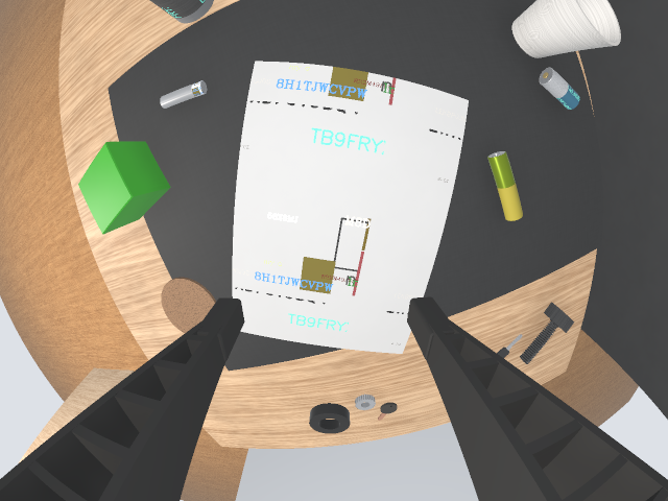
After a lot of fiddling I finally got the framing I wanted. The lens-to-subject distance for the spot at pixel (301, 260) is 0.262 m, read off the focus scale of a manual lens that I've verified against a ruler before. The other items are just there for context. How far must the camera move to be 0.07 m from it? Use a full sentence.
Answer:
That comes to 0.192 m.
